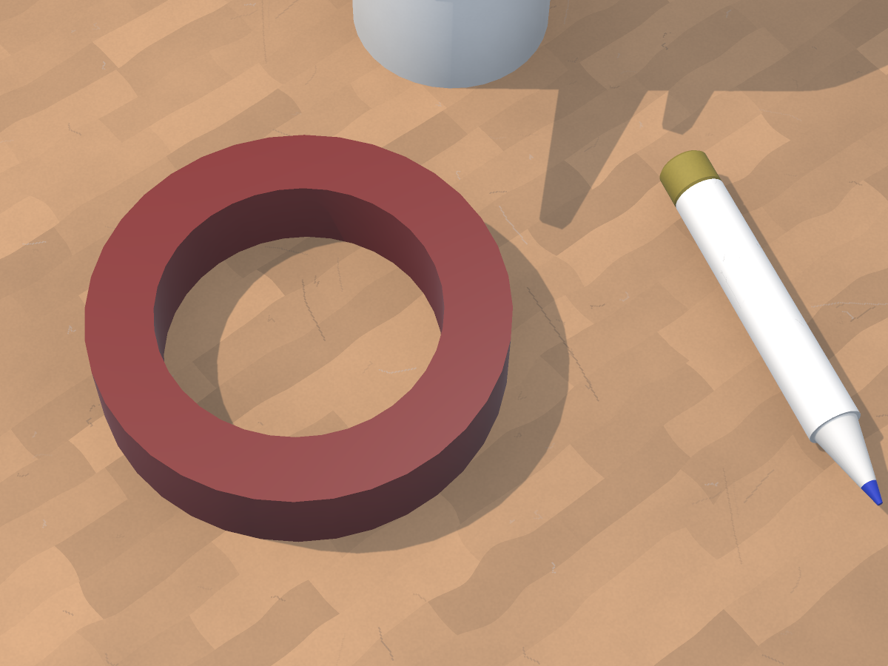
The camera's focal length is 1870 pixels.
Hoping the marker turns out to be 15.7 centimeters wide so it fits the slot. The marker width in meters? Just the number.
0.014

